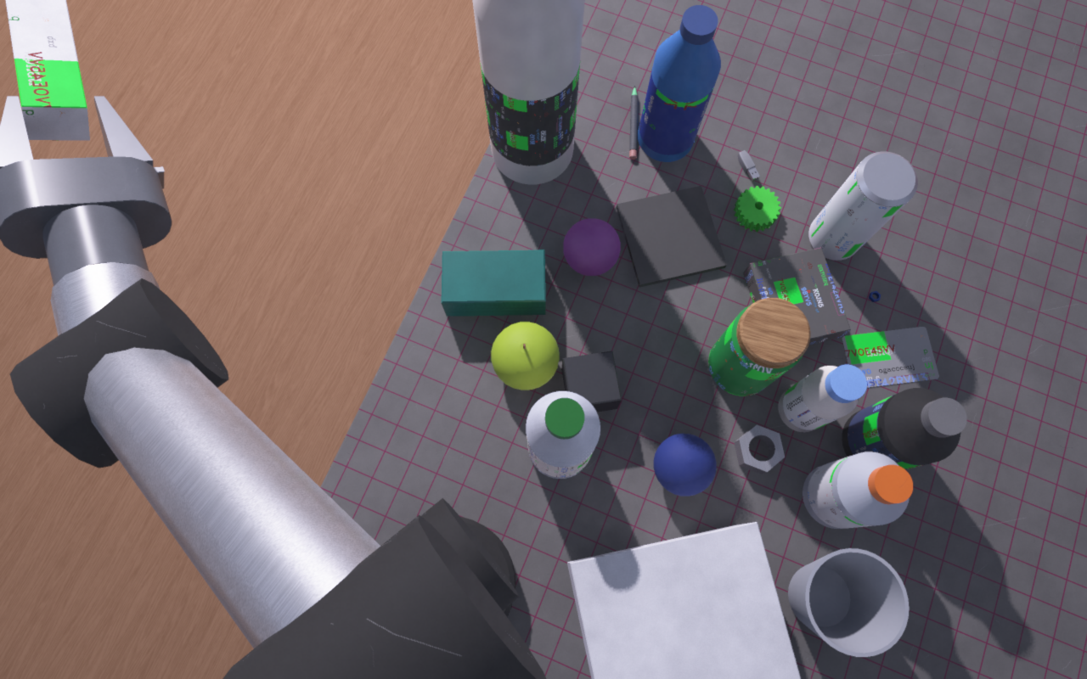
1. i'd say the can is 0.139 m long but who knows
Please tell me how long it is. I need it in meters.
0.122 m
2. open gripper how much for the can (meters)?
0.051 m
